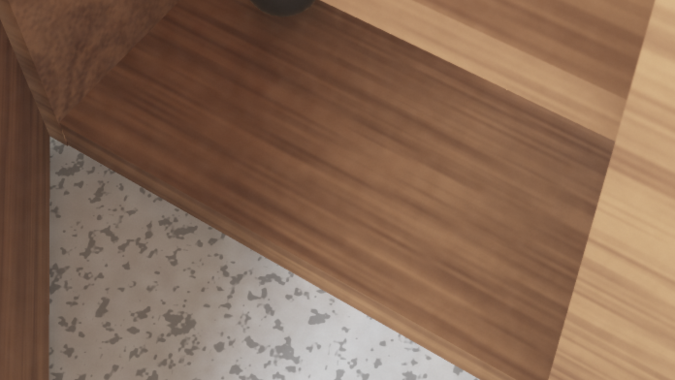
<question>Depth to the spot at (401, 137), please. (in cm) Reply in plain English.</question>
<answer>Measured from the camera, the spot at (401, 137) is 38.3 centimetres away.</answer>
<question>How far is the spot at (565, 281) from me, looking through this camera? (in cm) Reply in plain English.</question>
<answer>The spot at (565, 281) has a depth from the camera of 35.1 centimetres.</answer>
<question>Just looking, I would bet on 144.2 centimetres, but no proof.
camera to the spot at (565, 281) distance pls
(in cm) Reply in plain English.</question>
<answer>The distance from the camera to the spot at (565, 281) is 35.1 centimetres.</answer>
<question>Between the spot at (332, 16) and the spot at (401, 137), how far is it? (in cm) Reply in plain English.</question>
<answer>The 3D distance between the spot at (401, 137) and the spot at (332, 16) comes to 6 centimetres.</answer>
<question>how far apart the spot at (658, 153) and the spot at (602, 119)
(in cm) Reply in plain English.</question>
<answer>The Euclidean distance from the spot at (658, 153) to the spot at (602, 119) measures 2.8 centimetres.</answer>
